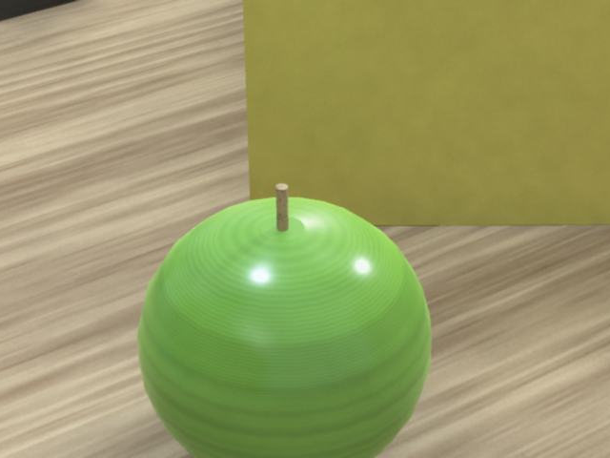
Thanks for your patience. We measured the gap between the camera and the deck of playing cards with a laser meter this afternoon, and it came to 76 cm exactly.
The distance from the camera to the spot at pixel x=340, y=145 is 37.4 cm.
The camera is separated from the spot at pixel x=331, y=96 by 36.5 cm.
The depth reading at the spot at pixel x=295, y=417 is 27 cm.
